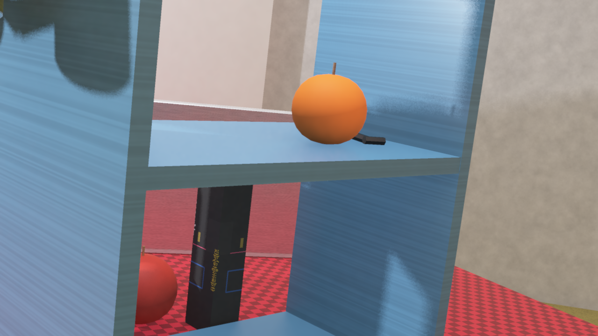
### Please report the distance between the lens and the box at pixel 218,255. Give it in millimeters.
Around 773 millimetres.

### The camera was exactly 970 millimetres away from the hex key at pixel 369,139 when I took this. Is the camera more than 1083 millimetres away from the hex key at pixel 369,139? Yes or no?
No.

